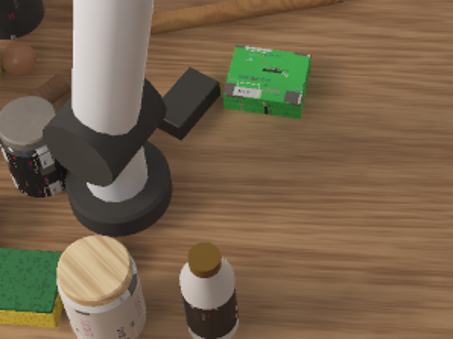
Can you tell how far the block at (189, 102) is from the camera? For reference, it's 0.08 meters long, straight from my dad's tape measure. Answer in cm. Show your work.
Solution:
True span ≈ 8.0 cm (your figure)
Endpoints: (163, 130), (208, 76)
Apparent span = √((208 - 163)² + (130 - 76)²) = 70 px
Focal length ≈ 1090 px
Depth = focal length · true span / apparent span = 1090 · 8.0 / 70 = 124.6 cm
